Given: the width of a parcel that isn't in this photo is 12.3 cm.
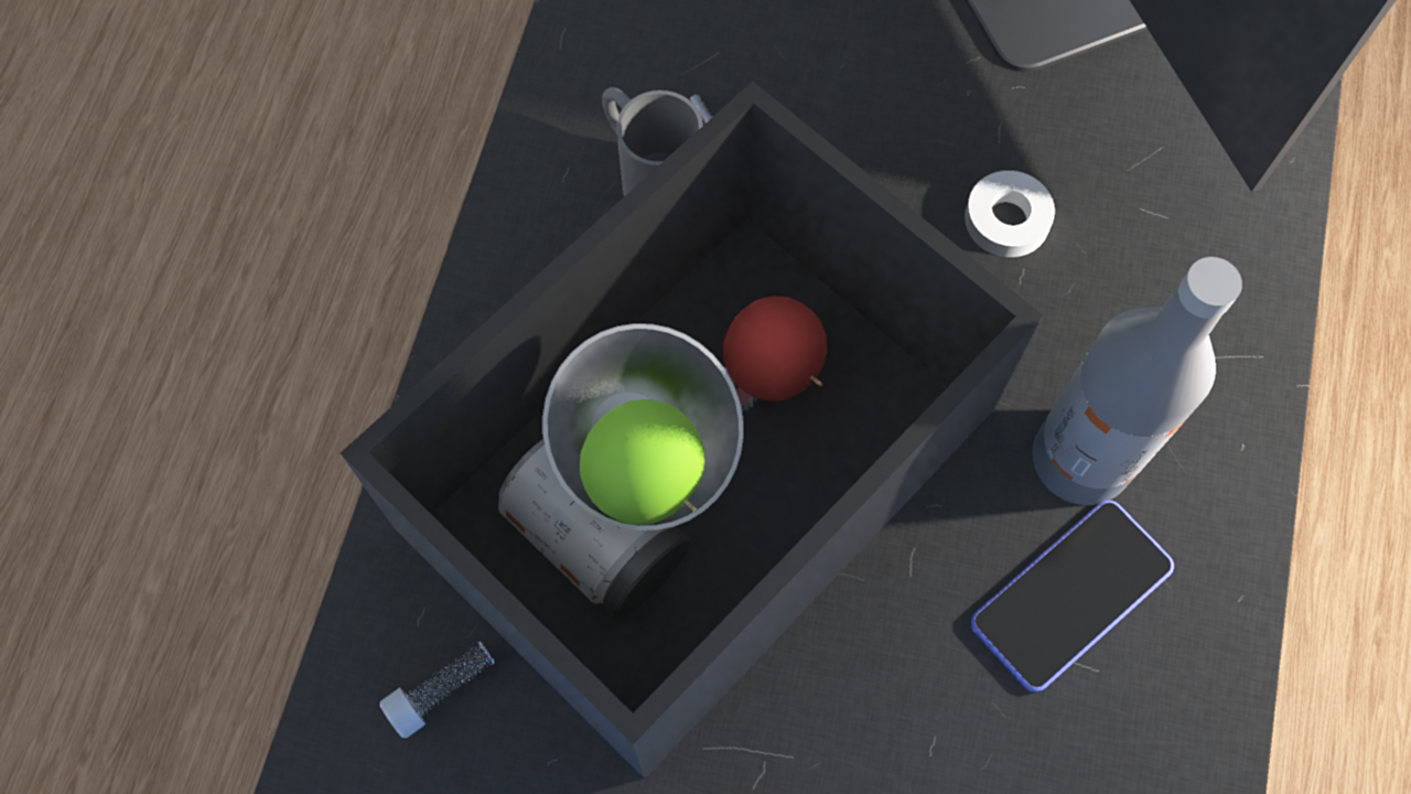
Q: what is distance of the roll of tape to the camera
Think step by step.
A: Actual span ≈ 6.6 cm
Opposite edges: (969, 200), (1049, 227)
Apparent span = √((1049 - 969)² + (227 - 200)²) = 84 px
Focal length ≈ 1440 px
Depth = focal length × actual span / apparent span = 1440 × 6.6 / 84 = 113.1 cm
